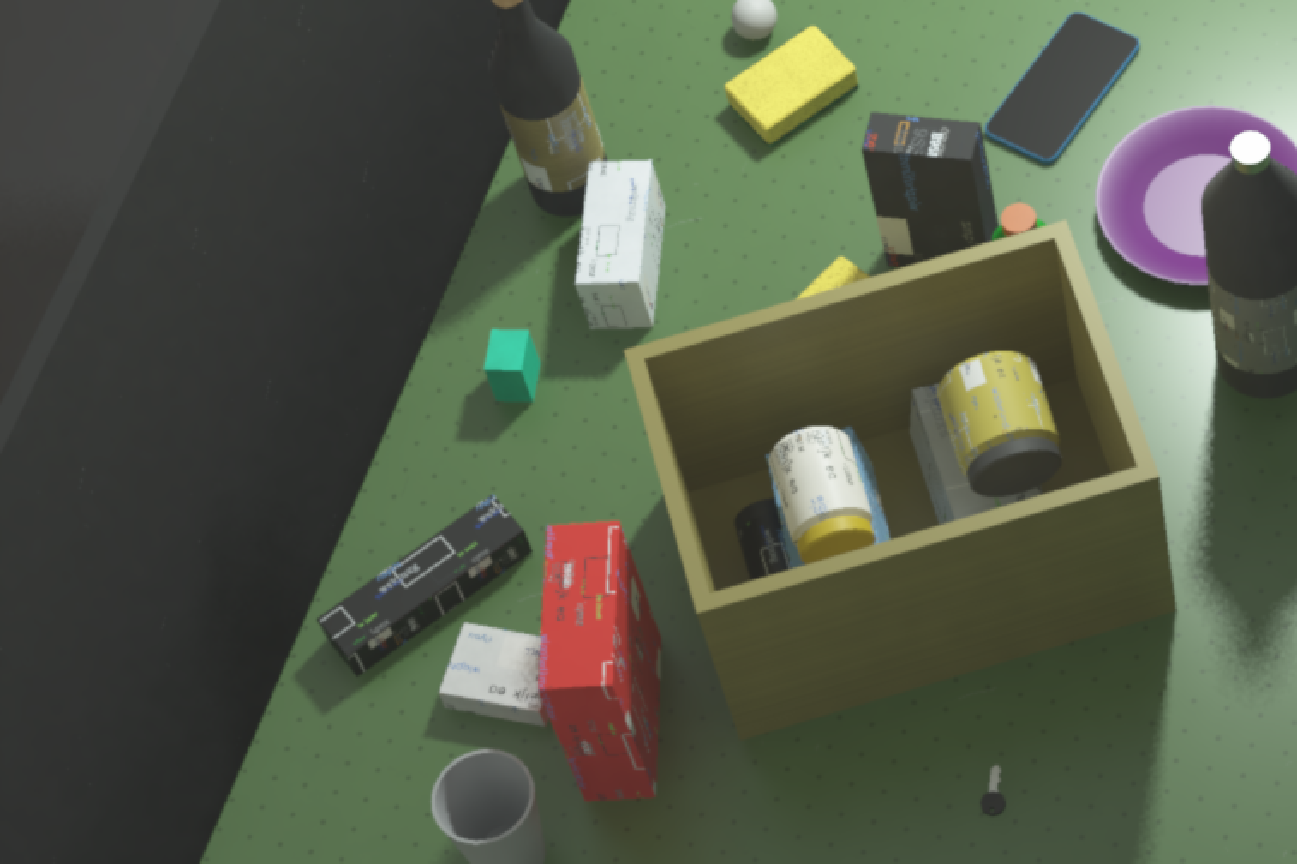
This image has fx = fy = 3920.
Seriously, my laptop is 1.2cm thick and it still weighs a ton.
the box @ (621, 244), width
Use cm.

7cm

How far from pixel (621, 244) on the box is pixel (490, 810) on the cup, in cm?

54cm

